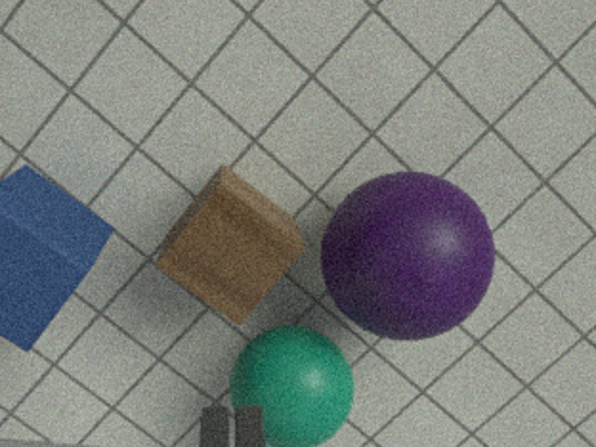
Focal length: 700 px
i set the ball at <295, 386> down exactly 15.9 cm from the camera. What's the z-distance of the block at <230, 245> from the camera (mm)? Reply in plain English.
Depth: 155 millimetres.
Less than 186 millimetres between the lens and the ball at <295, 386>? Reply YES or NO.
YES
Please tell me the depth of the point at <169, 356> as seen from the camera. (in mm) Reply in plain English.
186 millimetres.
